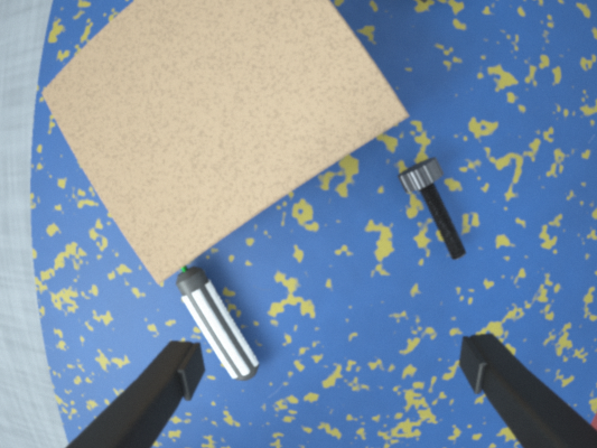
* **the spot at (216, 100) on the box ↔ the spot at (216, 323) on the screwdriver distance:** 10.5 cm
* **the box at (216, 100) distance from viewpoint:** 12.5 cm
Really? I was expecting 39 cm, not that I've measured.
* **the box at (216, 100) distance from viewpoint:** 12.5 cm
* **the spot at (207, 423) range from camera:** 21.2 cm
